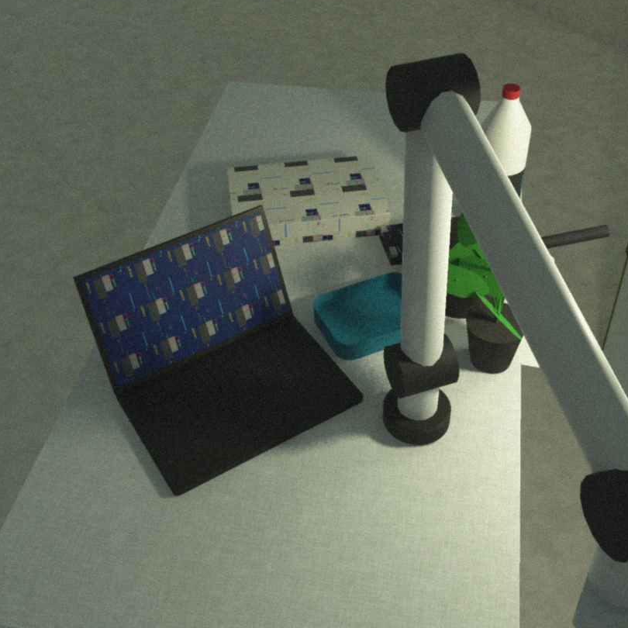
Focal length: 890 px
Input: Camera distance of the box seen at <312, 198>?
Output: 5.7 feet.
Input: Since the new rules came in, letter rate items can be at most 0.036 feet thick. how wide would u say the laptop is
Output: 1.1 feet.
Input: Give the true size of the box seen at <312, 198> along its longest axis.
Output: 1 foot.
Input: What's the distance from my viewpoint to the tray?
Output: 5.1 feet.
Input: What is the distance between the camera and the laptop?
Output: 4.9 feet.
